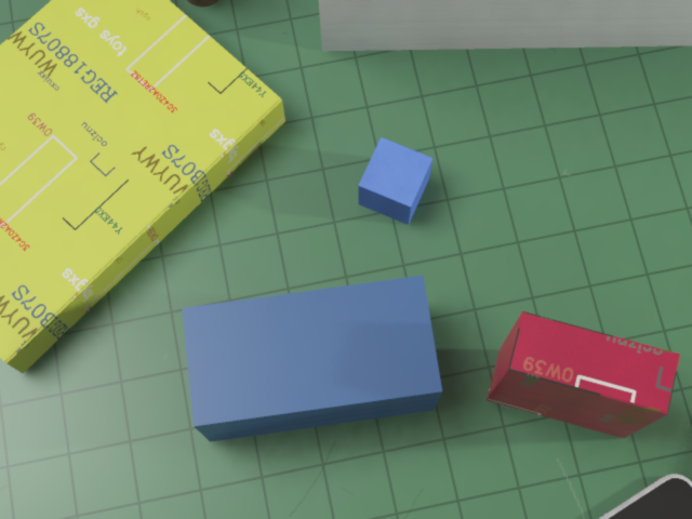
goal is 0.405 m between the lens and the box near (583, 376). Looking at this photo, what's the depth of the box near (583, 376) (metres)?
0.477
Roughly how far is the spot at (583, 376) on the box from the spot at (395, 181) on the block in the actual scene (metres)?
0.149
